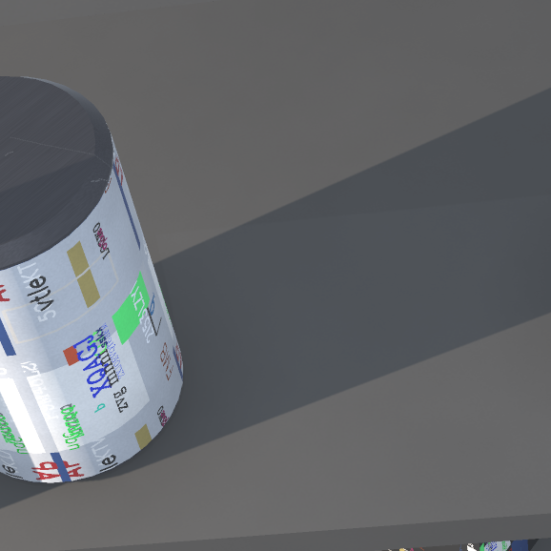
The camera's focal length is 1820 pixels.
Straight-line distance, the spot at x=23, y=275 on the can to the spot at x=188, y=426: 10.5 cm.
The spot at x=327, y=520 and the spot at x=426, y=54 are 19.6 cm apart.
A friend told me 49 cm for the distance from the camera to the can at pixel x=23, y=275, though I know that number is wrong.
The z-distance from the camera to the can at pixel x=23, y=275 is 48.4 cm.
